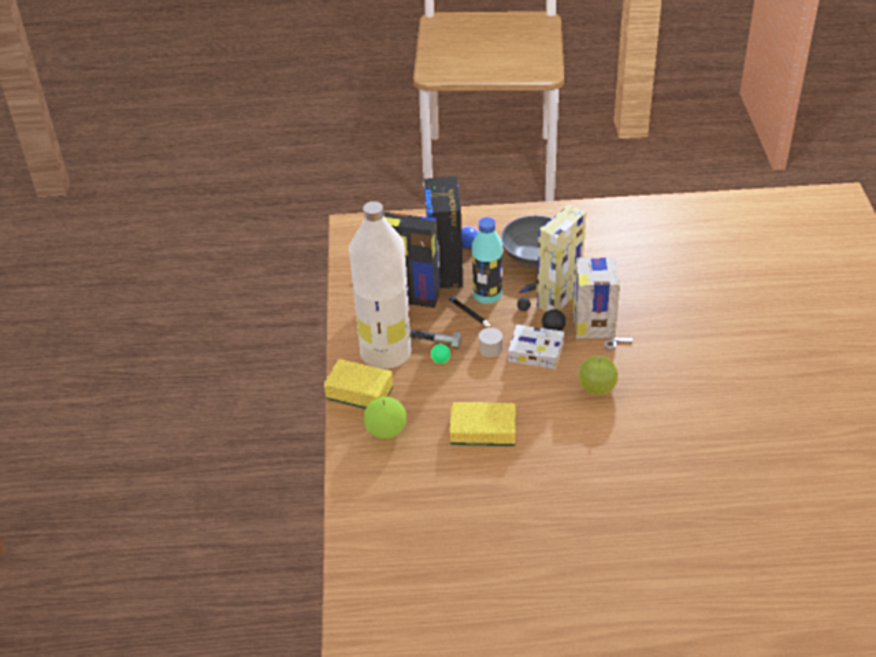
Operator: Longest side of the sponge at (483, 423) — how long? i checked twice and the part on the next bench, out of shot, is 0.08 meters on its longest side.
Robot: 0.1 meters
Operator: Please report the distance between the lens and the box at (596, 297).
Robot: 2.05 meters
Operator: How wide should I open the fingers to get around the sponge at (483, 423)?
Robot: 0.07 meters
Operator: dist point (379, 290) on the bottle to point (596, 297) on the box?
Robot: 0.37 meters
